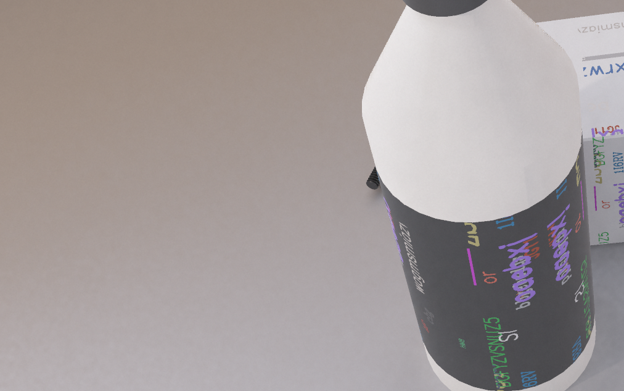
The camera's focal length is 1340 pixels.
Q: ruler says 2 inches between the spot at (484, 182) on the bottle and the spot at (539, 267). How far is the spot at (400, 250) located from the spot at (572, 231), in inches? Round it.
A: 2 inches.
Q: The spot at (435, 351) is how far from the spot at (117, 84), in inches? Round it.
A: 8 inches.
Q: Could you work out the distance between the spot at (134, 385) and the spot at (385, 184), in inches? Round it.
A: 6 inches.
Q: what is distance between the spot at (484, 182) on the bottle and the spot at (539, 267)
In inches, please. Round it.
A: 2 inches.
